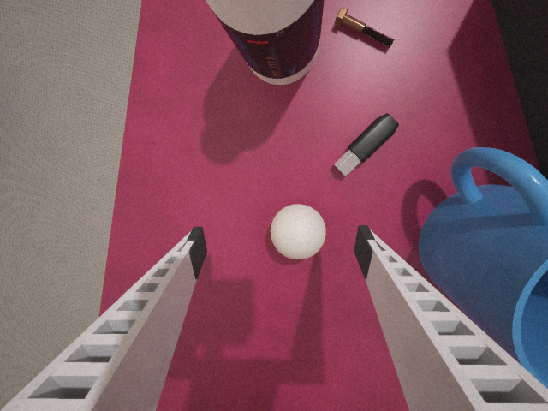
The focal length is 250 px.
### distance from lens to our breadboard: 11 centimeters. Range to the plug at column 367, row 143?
Roughly 16.9 centimeters.

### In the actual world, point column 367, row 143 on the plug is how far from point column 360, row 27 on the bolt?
Straight line: 7.4 centimeters.

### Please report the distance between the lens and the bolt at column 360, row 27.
The depth is 16 centimeters.

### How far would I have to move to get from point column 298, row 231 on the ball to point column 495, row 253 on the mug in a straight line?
9.9 centimeters or so.

